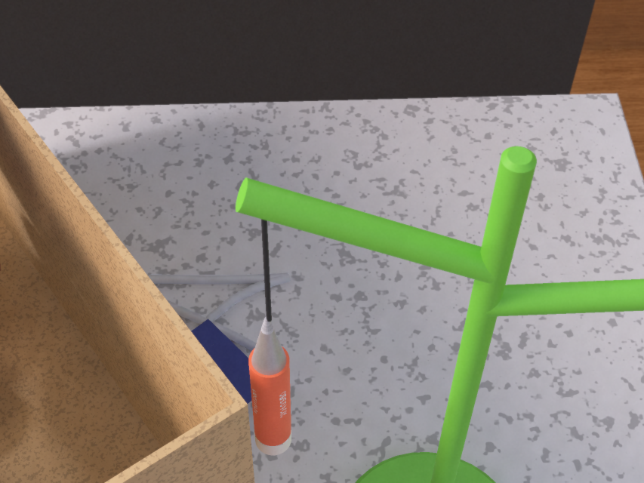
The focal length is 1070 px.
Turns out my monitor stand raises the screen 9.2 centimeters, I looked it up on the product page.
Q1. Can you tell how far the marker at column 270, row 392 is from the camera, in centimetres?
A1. 50.2 centimeters

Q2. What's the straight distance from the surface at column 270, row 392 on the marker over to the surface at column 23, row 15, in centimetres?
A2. 60.8 centimeters

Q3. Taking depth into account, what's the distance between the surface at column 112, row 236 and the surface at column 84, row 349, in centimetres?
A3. 23.5 centimeters

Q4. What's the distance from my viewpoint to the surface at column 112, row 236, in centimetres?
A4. 53.2 centimeters

